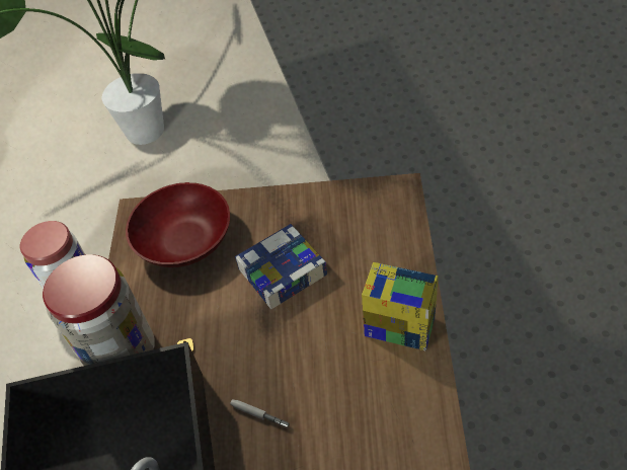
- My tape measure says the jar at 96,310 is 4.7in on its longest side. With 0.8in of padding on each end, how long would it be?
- 6.3in.
